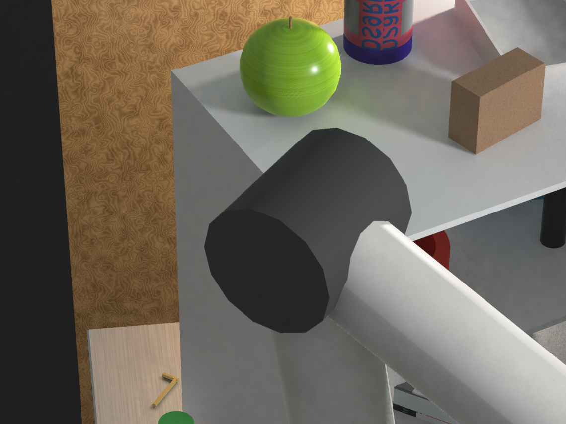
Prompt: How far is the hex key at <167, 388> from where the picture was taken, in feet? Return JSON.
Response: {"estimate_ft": 7.2}

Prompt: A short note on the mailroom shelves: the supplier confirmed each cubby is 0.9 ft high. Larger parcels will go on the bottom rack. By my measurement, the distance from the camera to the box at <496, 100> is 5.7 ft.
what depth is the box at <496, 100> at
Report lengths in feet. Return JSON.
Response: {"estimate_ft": 5.7}

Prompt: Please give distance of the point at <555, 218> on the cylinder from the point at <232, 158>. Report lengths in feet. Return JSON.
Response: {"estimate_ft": 0.9}

